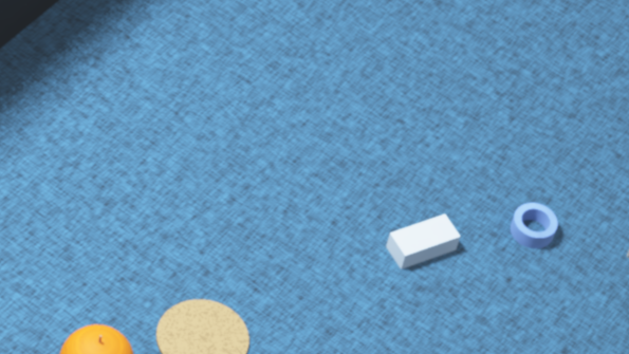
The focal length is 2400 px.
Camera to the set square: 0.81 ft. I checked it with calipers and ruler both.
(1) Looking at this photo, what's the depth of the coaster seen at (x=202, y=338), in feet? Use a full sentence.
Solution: The coaster seen at (x=202, y=338) is at a depth of 8 ft.
